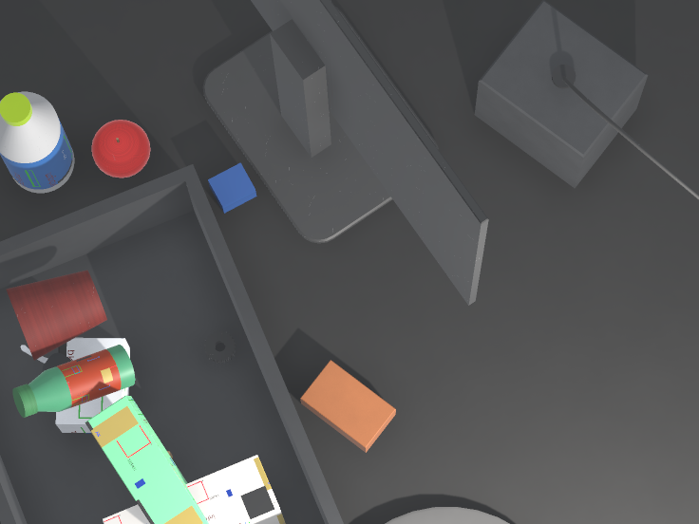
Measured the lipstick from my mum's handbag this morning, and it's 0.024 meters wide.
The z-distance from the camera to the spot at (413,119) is 2.16 meters.
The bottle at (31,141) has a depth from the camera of 2.48 meters.
